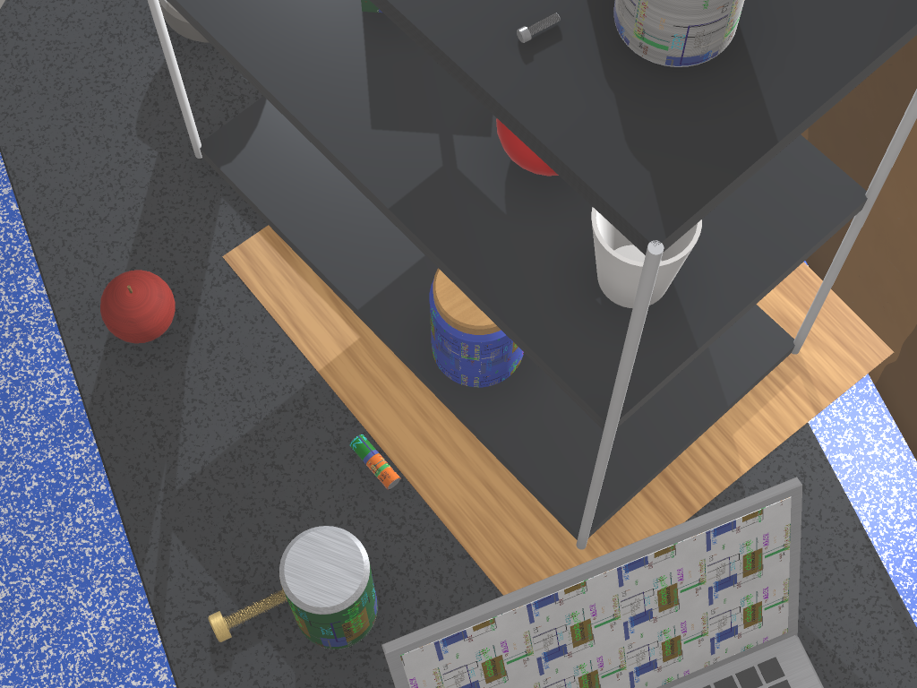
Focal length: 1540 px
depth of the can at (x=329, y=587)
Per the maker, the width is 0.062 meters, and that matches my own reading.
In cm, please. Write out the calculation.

Actual size ≈ 6.2 cm (from the question)
Edges: (287, 596), (372, 578)
Apparent size = √((372 - 287)² + (596 - 578)²) = 87 px
Depth = focal length · actual size / apparent size = 1540 · 6.2 / 87 = 109.7 cm
